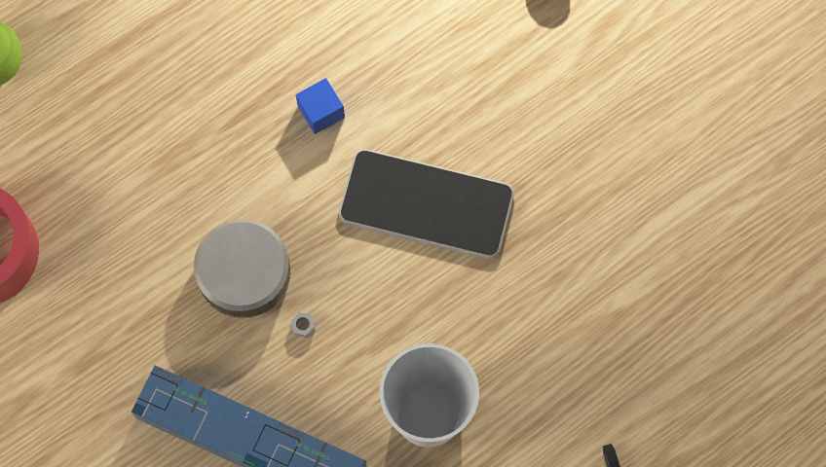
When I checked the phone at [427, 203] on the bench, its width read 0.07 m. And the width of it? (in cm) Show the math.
Actual size ≈ 7.0 cm (from the question)
There's nothing to calculate: the width is 7.0 cm.
